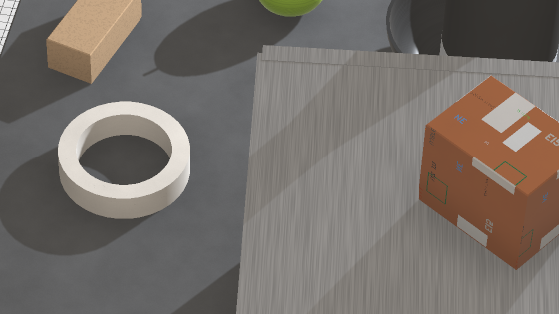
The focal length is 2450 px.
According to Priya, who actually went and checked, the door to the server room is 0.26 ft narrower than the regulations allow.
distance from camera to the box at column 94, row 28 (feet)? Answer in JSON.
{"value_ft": 6.6}
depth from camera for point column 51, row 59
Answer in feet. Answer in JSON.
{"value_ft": 6.6}
